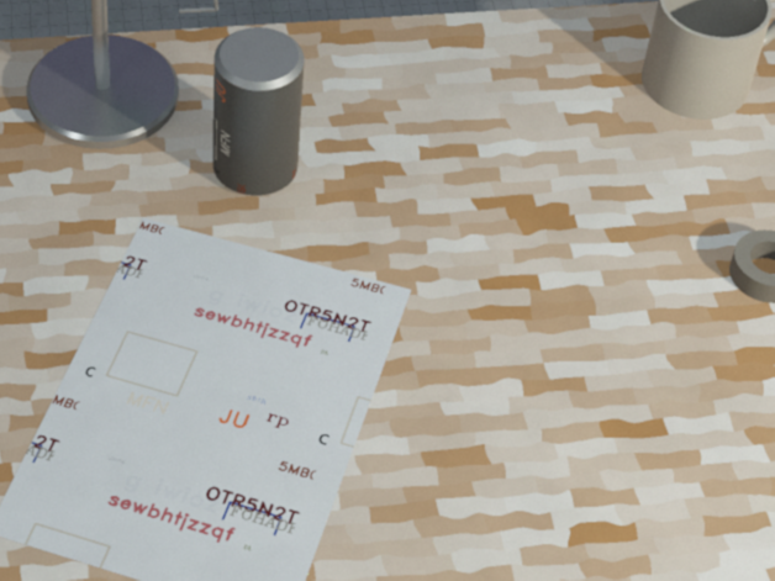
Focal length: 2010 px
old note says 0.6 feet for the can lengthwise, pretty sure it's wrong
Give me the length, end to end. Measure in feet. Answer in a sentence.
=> The longest visible dimension of the can is 0.4 feet.
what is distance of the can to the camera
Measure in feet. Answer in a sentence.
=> The can sits 4.8 feet from the camera.
